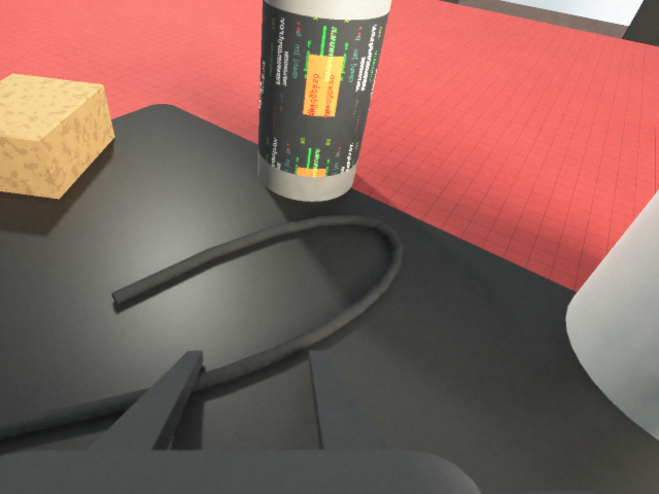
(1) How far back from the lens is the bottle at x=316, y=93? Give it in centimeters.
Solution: Its depth is about 18.1 centimetres.
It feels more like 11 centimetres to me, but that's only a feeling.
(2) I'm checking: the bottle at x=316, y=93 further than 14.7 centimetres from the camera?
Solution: Yes
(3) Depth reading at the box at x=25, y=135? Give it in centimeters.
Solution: Its depth is about 17.2 centimetres.
